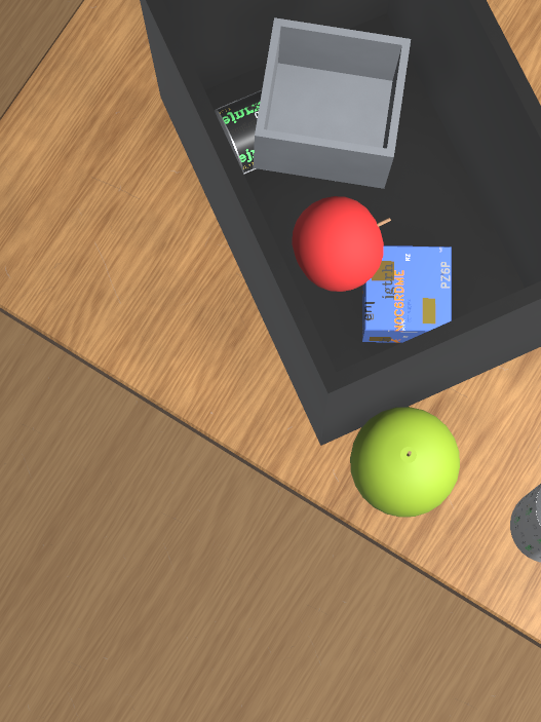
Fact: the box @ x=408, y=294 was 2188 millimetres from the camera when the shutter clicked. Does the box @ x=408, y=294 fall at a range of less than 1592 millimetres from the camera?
no
